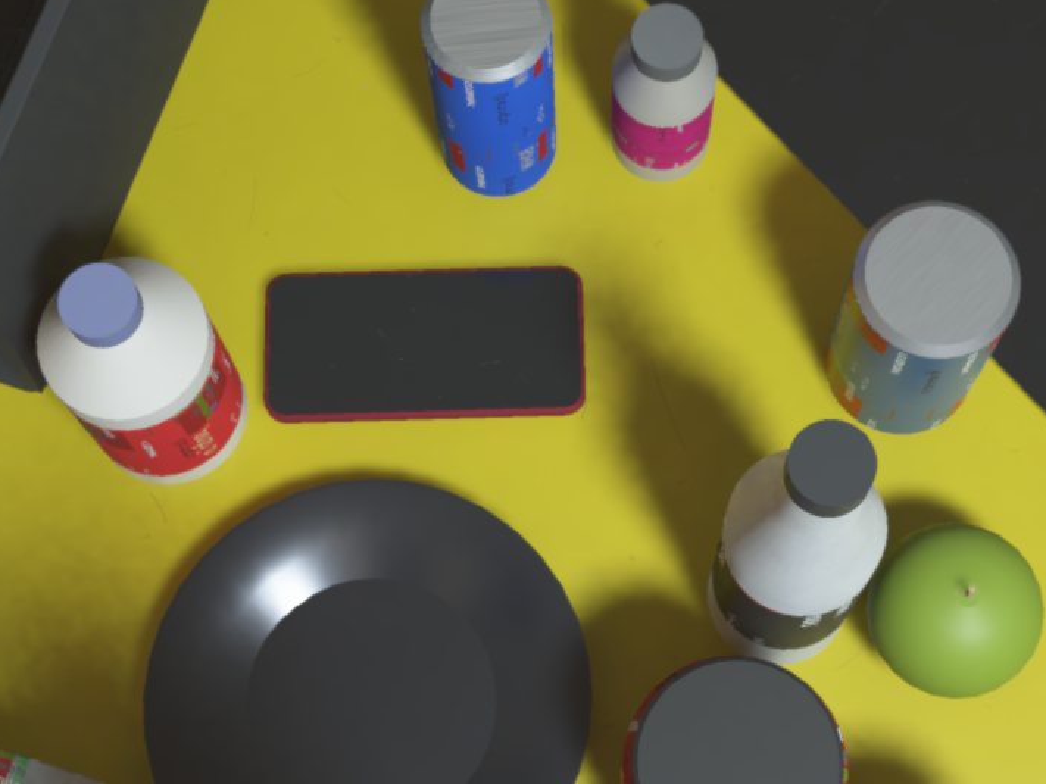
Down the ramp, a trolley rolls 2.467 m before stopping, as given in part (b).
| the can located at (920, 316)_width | 0.063 m |
